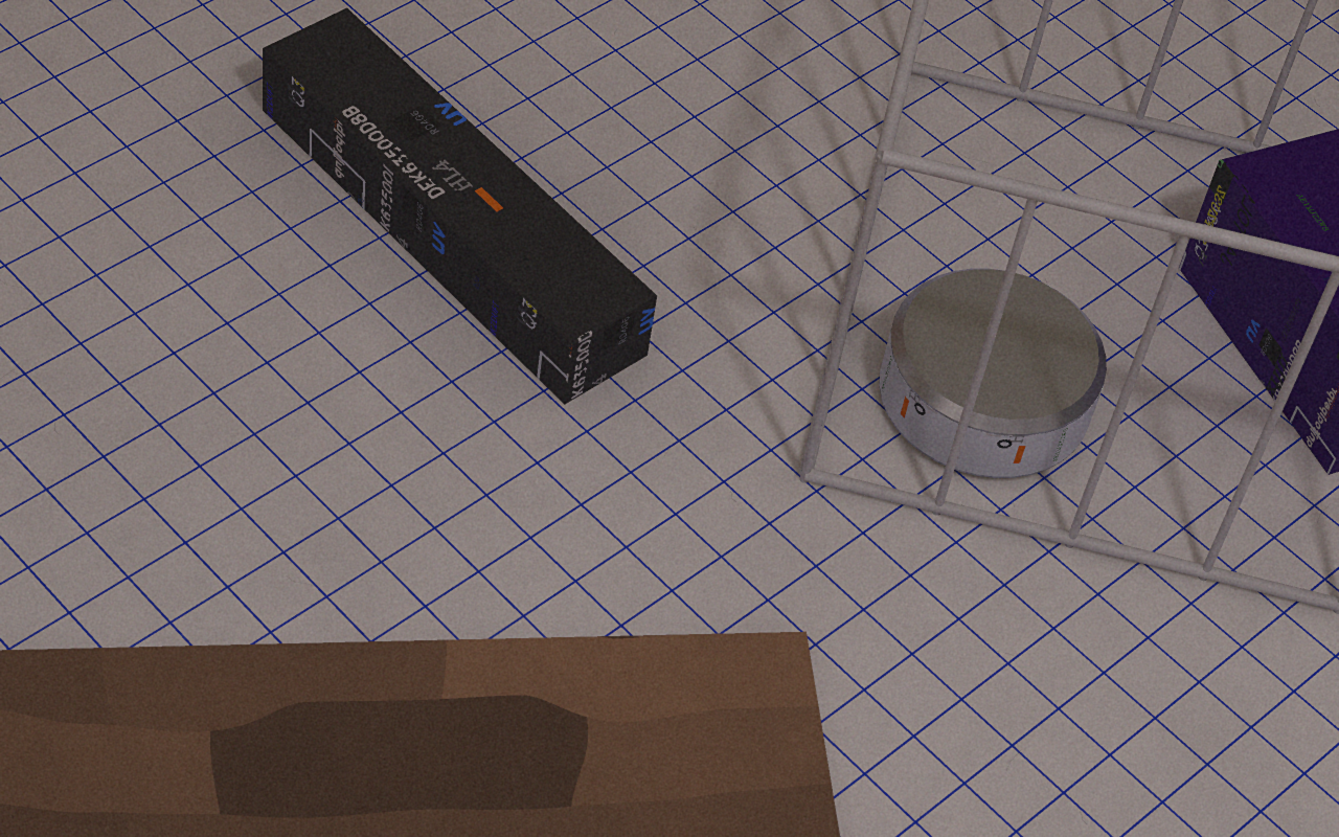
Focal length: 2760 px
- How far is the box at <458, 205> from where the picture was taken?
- Around 107.8 cm.
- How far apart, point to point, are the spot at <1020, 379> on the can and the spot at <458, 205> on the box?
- Somewhere around 22.9 cm.
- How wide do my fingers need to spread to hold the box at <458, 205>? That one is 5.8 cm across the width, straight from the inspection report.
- The stated value is 5.8 cm.
